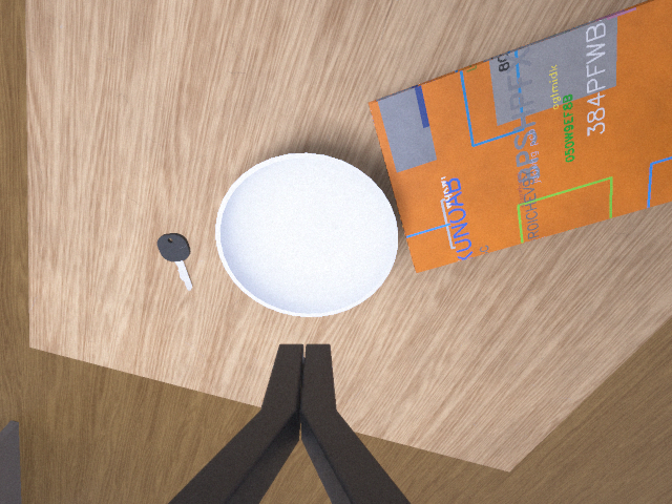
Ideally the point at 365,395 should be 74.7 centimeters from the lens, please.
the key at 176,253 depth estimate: 28.1 centimeters.
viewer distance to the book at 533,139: 23.2 centimeters.
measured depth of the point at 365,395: 36 centimeters.
